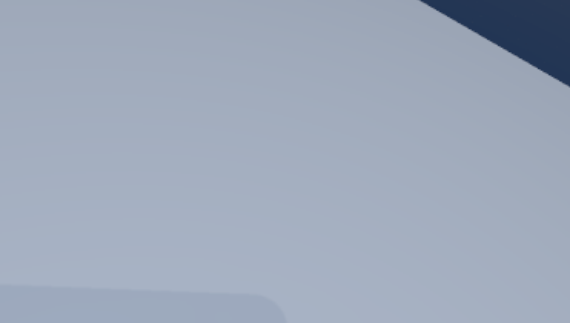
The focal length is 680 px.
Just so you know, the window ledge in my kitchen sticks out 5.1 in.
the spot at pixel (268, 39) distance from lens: 12 in
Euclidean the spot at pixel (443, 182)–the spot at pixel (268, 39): 4 in
